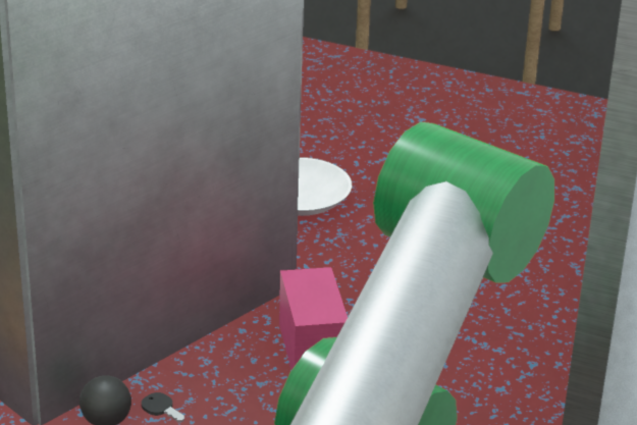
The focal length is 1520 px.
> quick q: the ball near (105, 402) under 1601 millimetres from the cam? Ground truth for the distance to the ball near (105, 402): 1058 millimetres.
Yep
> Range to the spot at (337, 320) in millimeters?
1114
